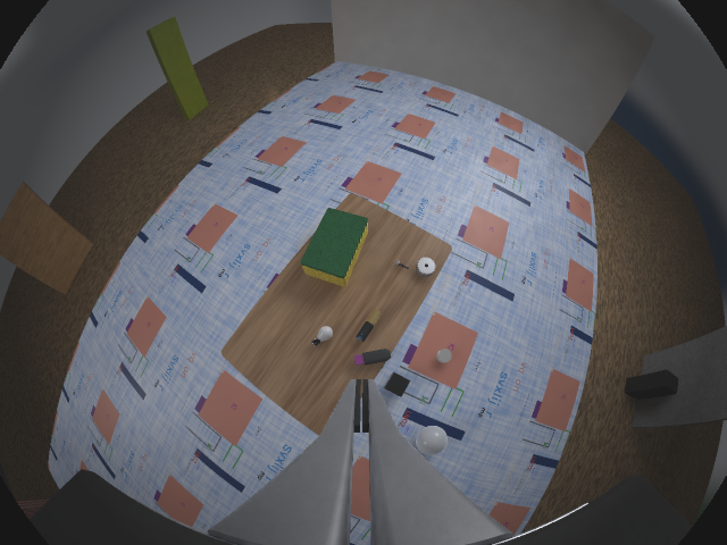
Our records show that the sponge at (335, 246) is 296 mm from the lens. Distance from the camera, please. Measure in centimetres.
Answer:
According to the information above, 29.6 cm.
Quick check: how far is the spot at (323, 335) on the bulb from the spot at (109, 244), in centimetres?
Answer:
Straight line: 149.1 cm.
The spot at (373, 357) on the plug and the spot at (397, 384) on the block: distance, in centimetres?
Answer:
3.9 cm
